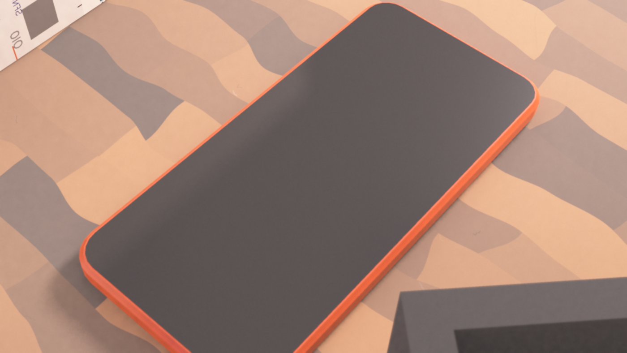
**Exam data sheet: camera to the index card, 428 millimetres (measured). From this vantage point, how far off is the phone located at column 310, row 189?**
273 millimetres

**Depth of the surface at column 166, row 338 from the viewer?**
242 millimetres

